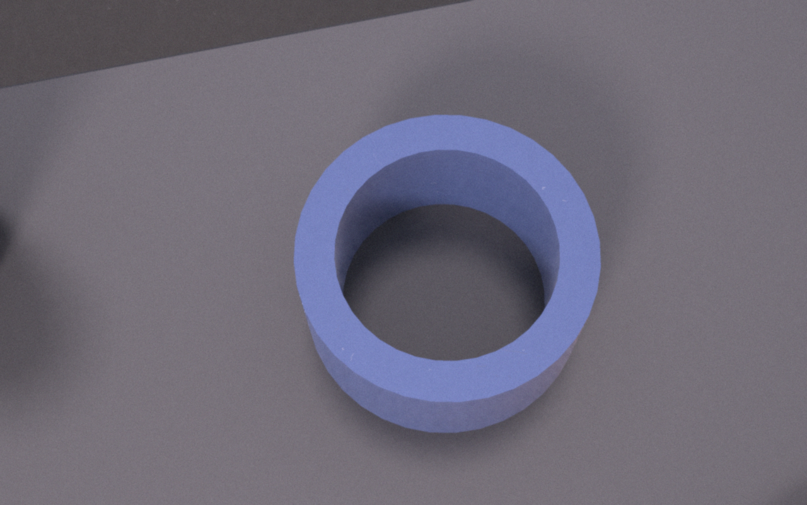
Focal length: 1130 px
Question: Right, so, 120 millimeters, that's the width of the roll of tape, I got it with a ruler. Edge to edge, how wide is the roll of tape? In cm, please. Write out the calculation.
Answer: Actual span = 12.0 cm (from the question)
There's nothing to calculate: the width is 12.0 cm.
